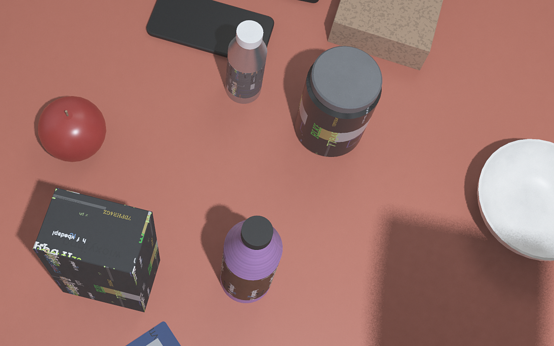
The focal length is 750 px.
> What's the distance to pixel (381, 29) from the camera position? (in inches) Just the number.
37.6
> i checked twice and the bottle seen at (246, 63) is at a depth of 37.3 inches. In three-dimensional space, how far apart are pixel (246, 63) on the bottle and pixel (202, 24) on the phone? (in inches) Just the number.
6.4
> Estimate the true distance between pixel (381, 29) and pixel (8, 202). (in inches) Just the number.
21.7
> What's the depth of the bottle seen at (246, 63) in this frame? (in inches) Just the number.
37.3
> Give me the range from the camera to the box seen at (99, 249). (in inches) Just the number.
29.8
